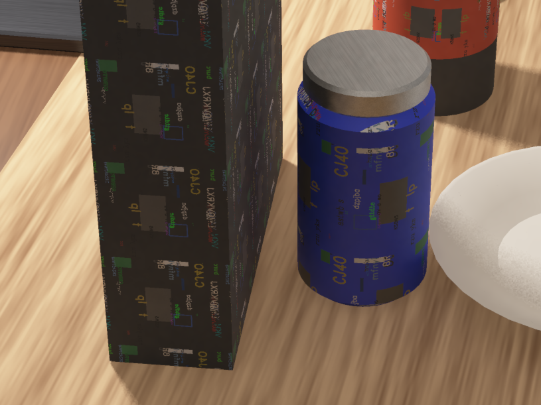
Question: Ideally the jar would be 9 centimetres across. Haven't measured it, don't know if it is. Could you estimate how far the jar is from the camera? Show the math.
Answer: True span: about 6.6 cm
Endpoints: (297, 168), (431, 168)
Span in the image = 431 - 297 = 134 px
Focal length: about 1720 px
Distance = focal length * true span / span in the image = 1720 * 6.6 / 134 = 84.7 cm
